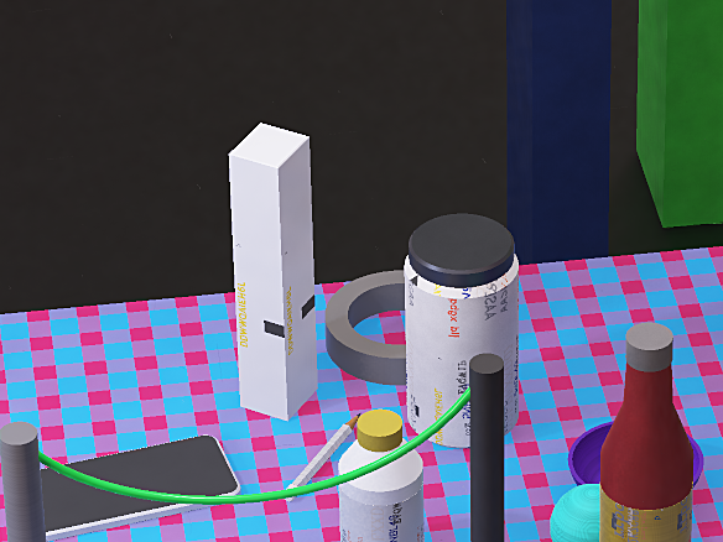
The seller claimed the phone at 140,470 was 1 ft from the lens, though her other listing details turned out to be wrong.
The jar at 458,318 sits 9.6 ft from the camera.
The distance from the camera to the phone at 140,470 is 9.8 ft.
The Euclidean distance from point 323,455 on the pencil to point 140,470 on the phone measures 0.4 ft.
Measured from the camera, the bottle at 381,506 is 9.3 ft away.
